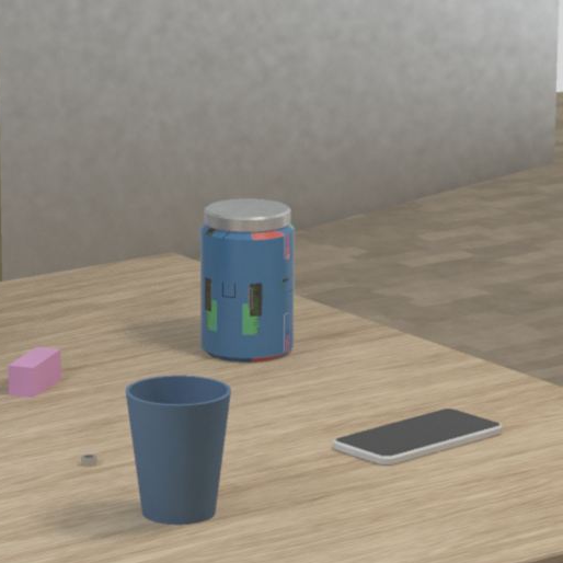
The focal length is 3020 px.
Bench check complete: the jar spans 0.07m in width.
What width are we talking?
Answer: 0.07m.
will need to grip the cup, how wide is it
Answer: 0.06m.
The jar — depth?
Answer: 2.28m.
